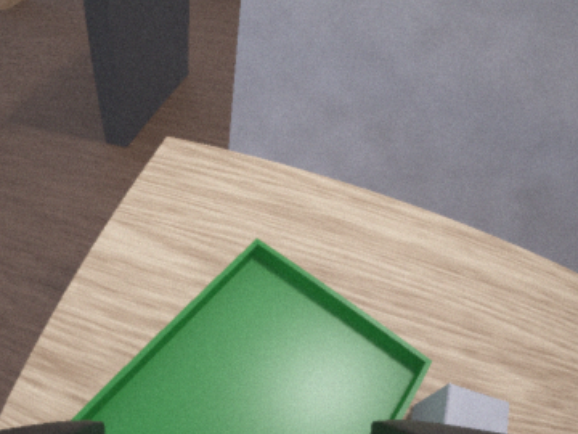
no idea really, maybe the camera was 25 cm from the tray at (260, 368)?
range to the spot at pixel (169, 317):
26 cm
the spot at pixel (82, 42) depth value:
181 cm
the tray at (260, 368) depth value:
24 cm
